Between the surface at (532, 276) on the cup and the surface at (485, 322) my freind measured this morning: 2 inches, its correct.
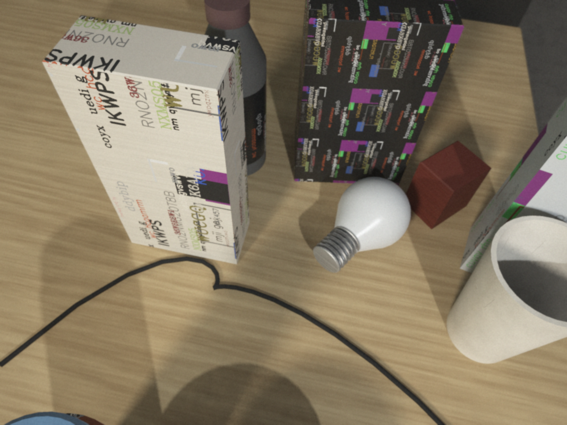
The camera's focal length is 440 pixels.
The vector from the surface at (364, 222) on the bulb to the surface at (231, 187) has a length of 4 inches.
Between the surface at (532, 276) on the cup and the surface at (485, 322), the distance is 2 inches.
